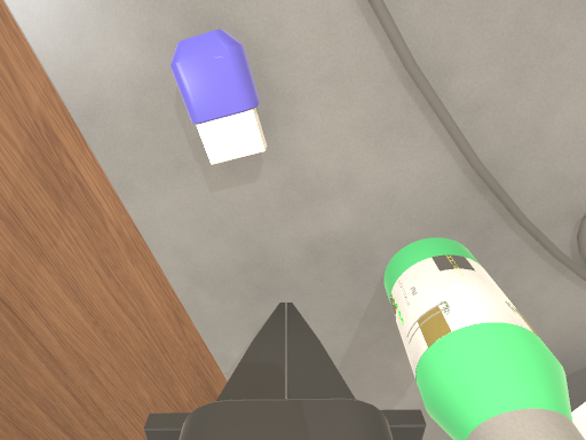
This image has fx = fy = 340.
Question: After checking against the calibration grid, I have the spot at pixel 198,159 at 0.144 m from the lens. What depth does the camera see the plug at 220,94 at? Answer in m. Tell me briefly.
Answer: 0.117 m.

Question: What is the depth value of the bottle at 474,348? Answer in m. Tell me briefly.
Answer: The depth is 0.102 m.

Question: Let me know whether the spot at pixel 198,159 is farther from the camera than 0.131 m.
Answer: Yes

